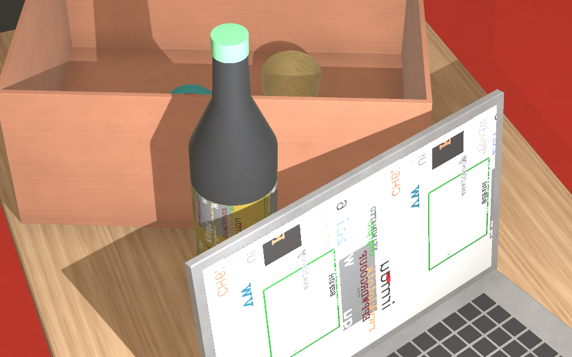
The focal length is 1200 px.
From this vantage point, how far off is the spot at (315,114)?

110 cm.

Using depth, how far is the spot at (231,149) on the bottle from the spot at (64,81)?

45.3 cm.

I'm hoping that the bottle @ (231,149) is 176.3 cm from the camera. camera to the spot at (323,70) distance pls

139.3 cm.

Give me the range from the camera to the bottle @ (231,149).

98.4 cm.

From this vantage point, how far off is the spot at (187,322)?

111.6 cm.

